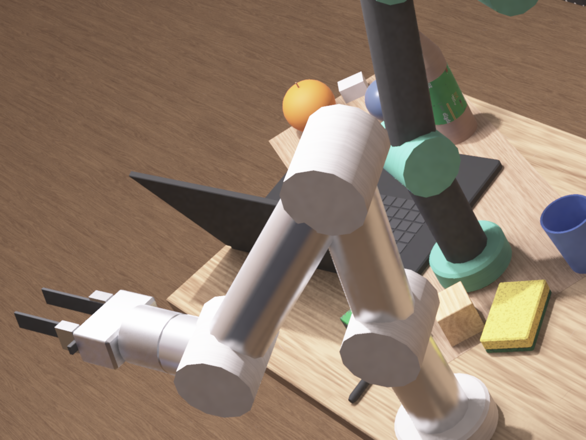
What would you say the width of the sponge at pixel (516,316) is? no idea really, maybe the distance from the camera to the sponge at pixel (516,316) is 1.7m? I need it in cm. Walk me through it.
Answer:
Depth: about 203.2 cm
Edge pixels: (491, 308), (541, 324)
Span in pixels = sqrt((541 - 491)^2 + (324 - 308)^2) = 52 px
Focal length: about 1670 px
Actual span = depth * span in pixels / focal length = 203.2 * 52 / 1670 = 6.3 cm
